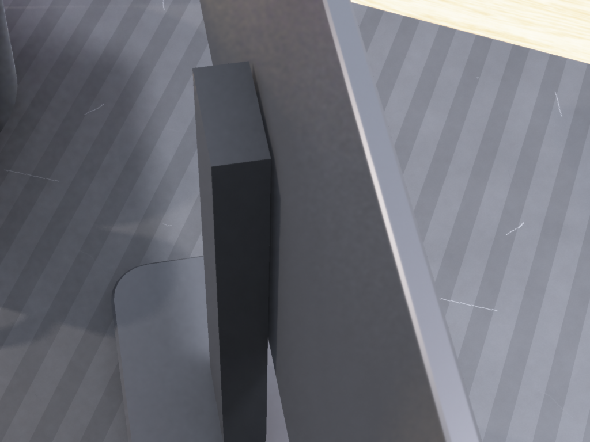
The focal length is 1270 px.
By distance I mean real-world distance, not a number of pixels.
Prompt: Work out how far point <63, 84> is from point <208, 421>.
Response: About 29.4 centimetres apart.

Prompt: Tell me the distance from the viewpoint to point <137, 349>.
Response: About 78.2 centimetres from the camera.

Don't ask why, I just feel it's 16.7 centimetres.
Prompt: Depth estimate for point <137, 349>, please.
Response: Approximately 78.2 centimetres.

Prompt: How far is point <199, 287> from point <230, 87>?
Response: Estimated: 27.9 centimetres.

